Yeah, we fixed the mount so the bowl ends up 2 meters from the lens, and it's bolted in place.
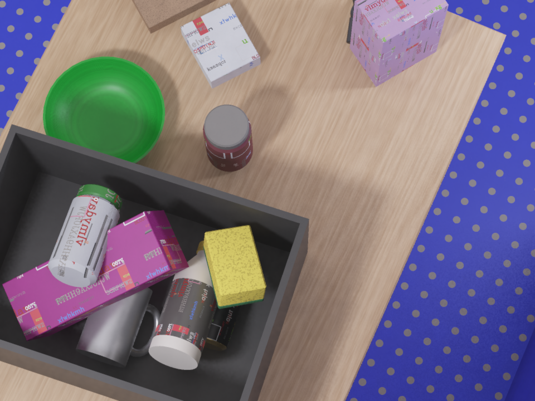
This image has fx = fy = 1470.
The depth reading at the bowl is 2 meters.
